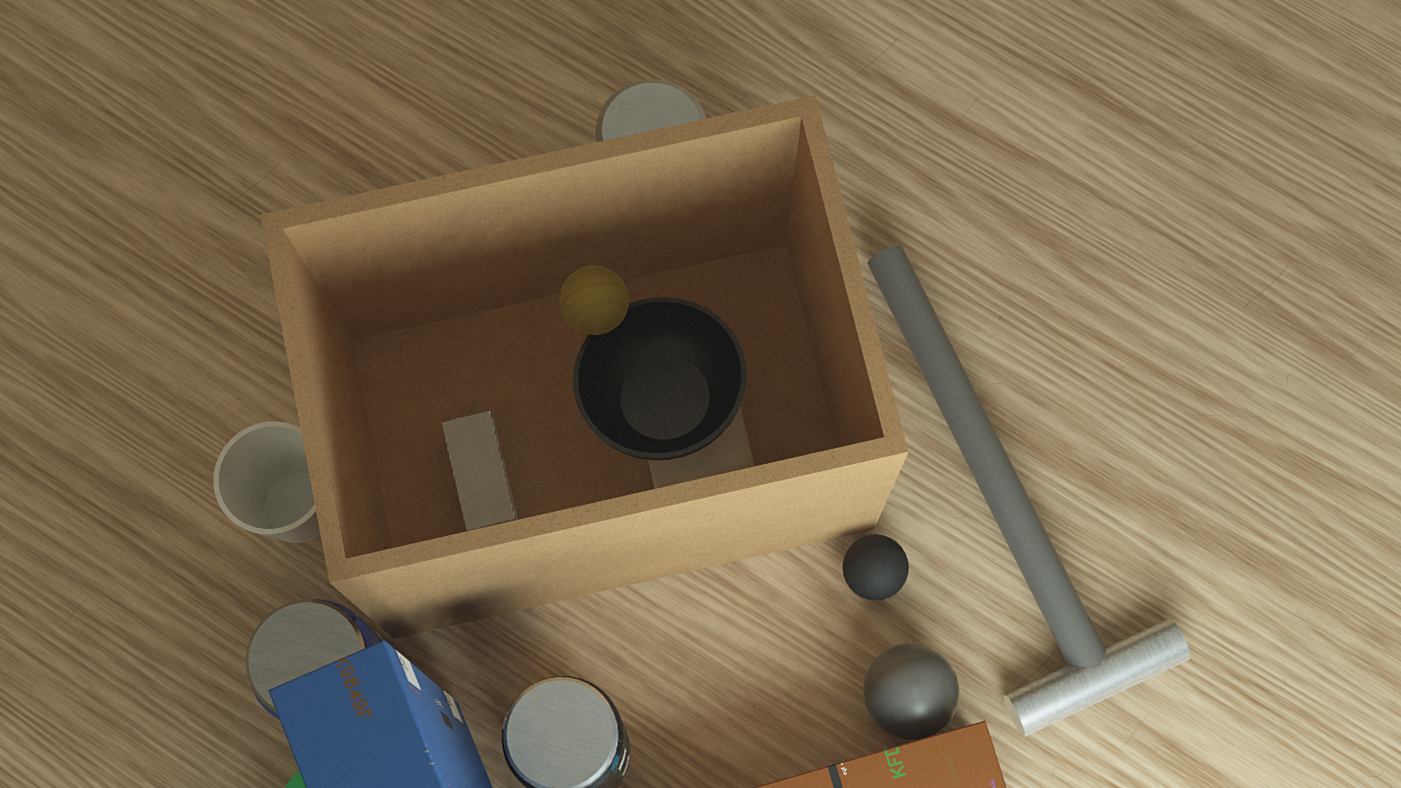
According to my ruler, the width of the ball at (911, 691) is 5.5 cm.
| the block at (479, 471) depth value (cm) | 122.1 |
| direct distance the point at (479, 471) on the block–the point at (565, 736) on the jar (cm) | 19.8 |
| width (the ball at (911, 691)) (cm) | 5.5 |
